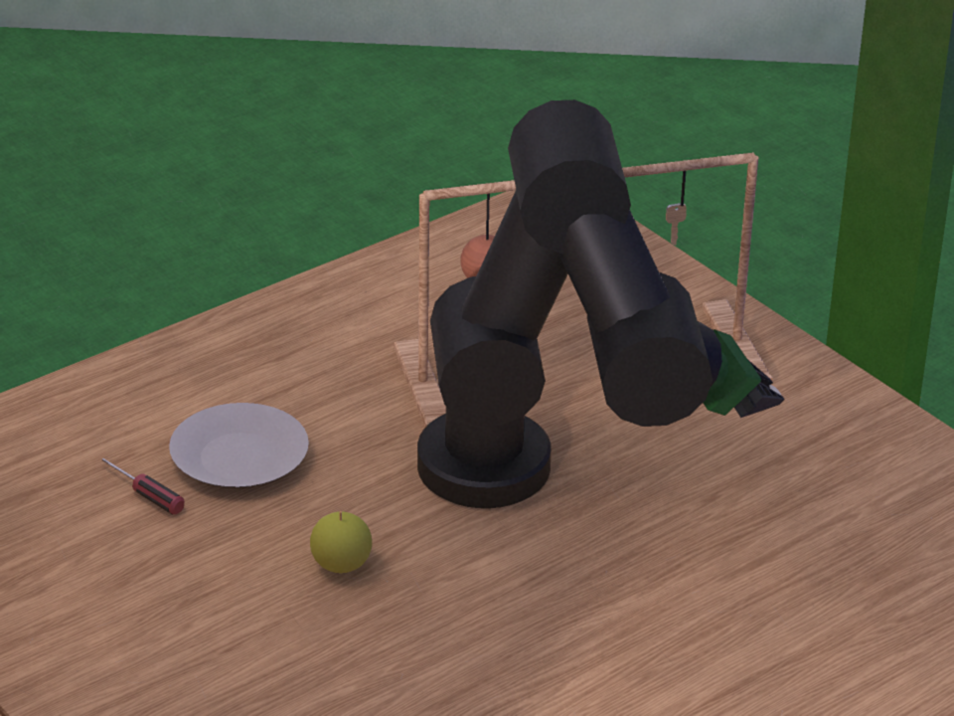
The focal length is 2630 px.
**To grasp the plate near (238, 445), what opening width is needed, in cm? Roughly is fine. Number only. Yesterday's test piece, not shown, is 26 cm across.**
15

